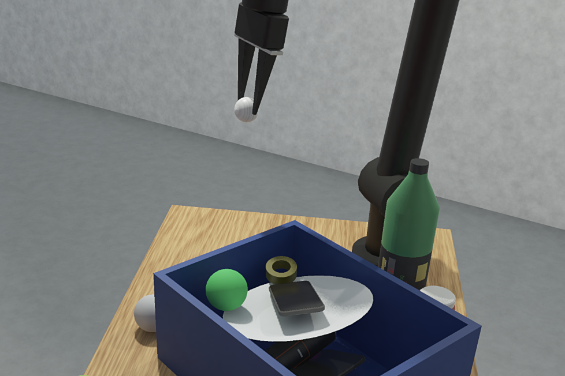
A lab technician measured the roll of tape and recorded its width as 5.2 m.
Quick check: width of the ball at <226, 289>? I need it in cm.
6.5 centimetres.
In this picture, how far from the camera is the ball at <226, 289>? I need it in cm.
113.7 centimetres.
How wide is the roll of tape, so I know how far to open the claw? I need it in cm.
It looks closer to 5.2 centimetres, so I'd double-check that 5.2 m.
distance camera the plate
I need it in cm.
113 centimetres.
